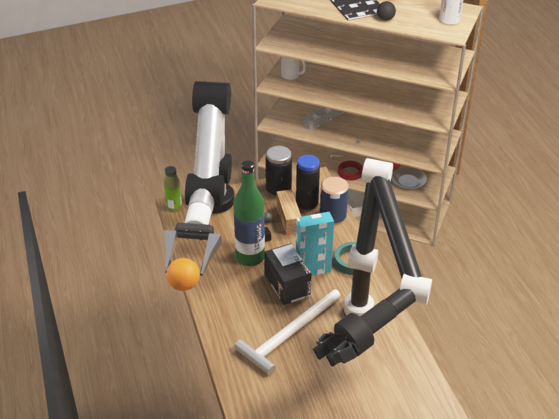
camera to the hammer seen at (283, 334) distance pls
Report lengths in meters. roughly 2.1 m
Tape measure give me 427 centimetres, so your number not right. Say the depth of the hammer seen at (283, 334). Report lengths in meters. 4.27 m
